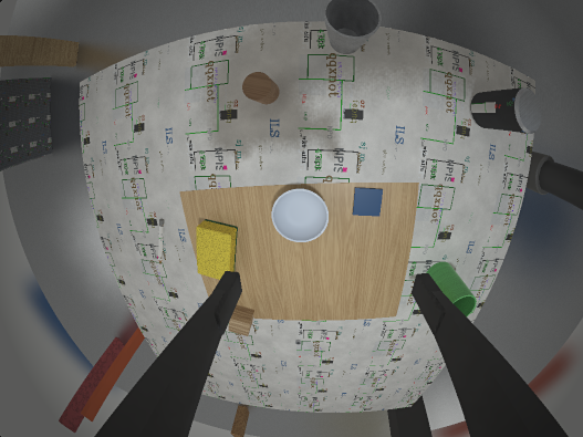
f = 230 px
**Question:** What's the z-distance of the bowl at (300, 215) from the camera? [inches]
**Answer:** 15.4 inches.

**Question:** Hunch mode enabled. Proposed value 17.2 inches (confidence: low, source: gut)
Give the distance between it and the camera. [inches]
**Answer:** 15.4 inches.

